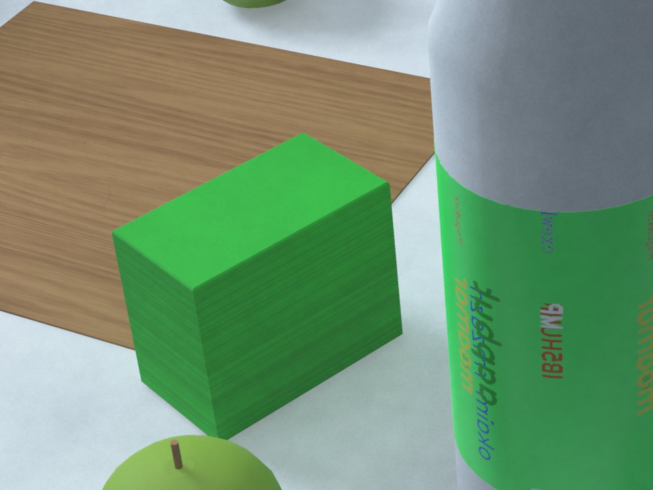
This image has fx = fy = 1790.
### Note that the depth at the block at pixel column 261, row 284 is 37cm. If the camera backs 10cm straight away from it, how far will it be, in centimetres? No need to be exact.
47cm.

